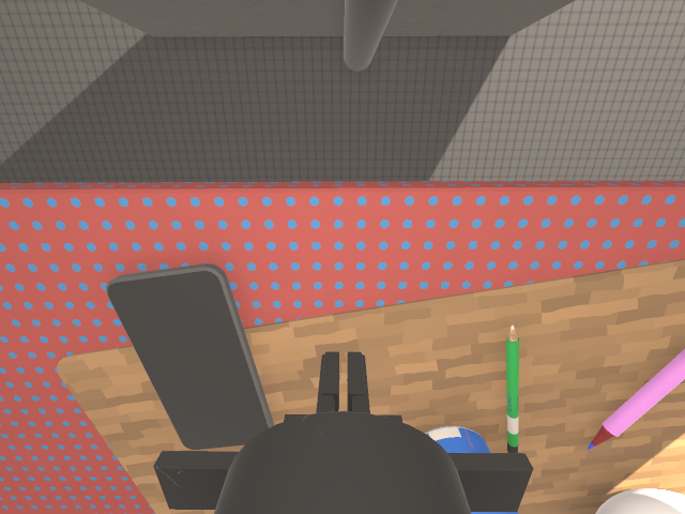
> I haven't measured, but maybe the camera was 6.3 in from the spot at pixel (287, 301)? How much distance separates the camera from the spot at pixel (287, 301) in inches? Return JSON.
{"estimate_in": 8}
